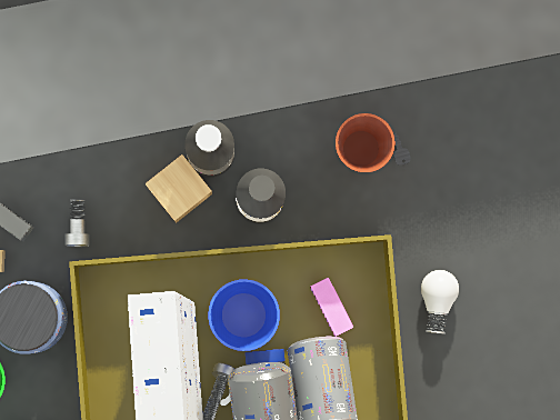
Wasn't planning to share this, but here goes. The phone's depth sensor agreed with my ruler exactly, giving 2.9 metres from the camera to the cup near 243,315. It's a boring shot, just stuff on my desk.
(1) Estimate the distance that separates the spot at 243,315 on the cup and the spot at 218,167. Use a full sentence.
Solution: The vector from the spot at 243,315 on the cup to the spot at 218,167 has a length of 0.25 metres.
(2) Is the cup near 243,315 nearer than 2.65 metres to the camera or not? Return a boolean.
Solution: false
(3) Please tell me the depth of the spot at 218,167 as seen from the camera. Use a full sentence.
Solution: The camera is separated from the spot at 218,167 by 2.76 metres.
